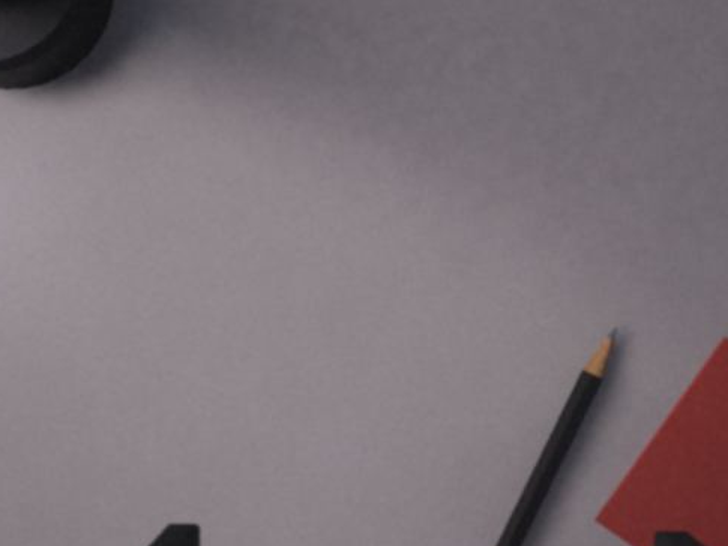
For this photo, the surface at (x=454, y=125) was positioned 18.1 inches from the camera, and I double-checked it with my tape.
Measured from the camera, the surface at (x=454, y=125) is 18.1 inches away.
